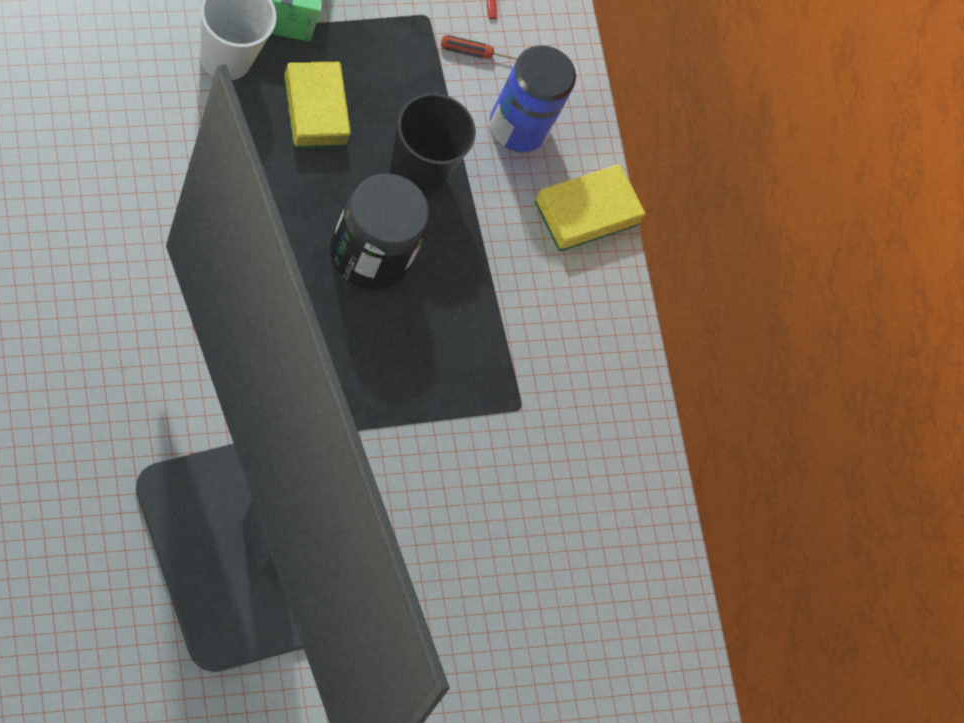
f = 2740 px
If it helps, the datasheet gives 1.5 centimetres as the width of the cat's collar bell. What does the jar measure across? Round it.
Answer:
8 centimetres
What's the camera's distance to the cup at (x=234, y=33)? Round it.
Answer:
290 centimetres
